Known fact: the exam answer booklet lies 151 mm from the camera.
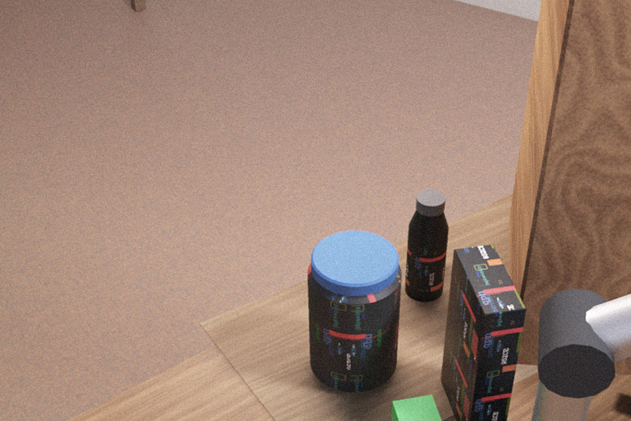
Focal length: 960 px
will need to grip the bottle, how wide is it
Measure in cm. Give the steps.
Depth: about 101.1 cm
Edge pixels: (407, 243), (446, 247)
Span in pixels = sqrt((446 - 407)^2 + (247 - 243)^2) = 39 px
Actual span = depth * span in pixels / focal length = 101.1 * 39 / 960 = 4.1 cm
